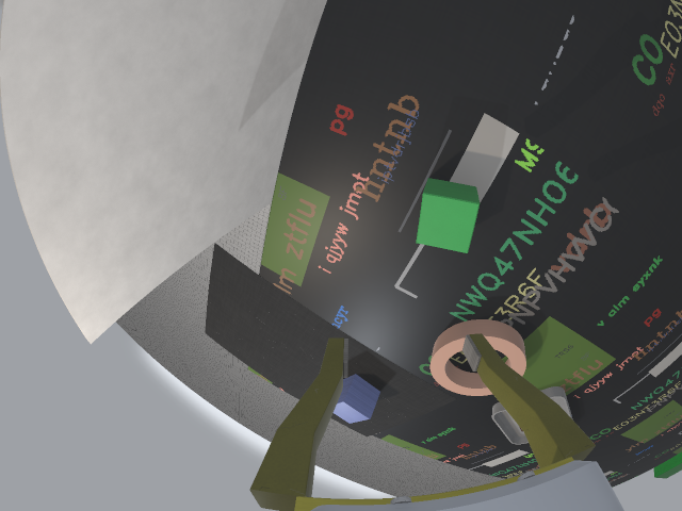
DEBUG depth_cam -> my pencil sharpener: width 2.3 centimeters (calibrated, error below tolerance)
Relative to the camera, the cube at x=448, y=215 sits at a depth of 18.4 centimeters.
